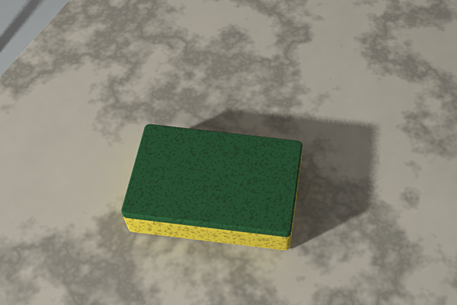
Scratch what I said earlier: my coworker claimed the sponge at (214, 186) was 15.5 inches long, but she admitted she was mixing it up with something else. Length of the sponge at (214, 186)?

3.9 inches

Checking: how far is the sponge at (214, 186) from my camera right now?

15.5 inches

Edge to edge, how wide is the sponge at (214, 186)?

2.7 inches

